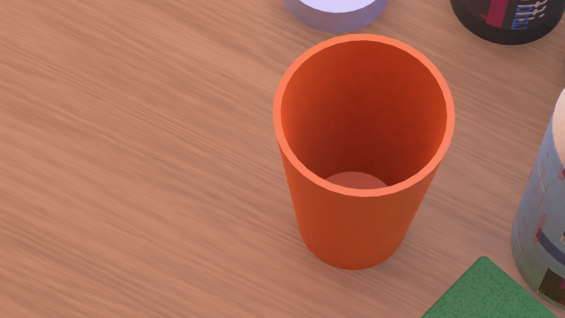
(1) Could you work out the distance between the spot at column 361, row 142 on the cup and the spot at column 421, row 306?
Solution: 7.6 centimetres or so.
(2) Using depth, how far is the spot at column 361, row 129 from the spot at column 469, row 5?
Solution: Roughly 9.3 centimetres.
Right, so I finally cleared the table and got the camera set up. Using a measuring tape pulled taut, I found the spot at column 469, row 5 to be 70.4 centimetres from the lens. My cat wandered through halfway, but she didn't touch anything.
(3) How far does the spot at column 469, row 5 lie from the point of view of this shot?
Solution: Based on your figure, 70.4 centimetres.
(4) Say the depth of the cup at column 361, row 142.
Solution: The depth is 66.3 centimetres.
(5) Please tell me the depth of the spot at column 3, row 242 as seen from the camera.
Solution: Depth: 67.6 centimetres.
